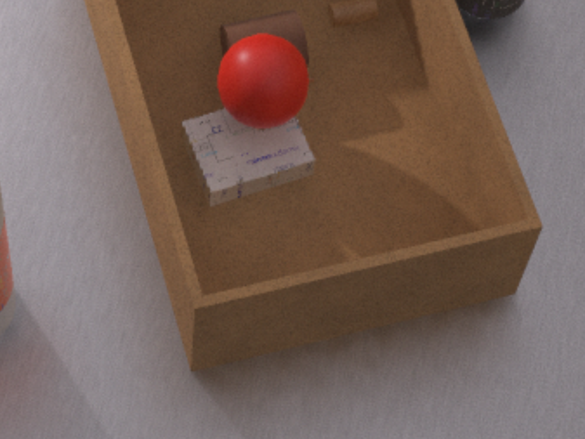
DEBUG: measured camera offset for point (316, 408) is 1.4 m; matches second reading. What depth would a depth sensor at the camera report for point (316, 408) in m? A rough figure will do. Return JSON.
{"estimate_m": 1.4}
